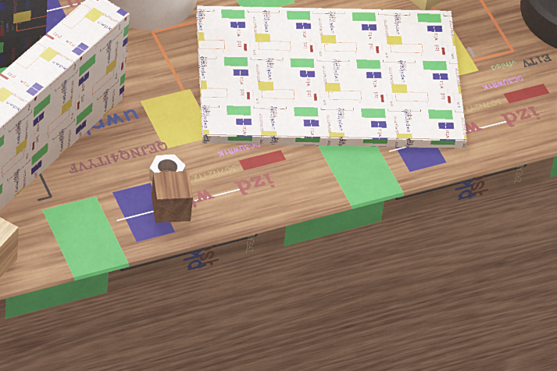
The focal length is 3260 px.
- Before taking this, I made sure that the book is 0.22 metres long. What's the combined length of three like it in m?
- It works out to 0.66 metres.
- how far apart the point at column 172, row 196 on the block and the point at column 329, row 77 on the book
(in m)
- It comes to 0.21 metres.
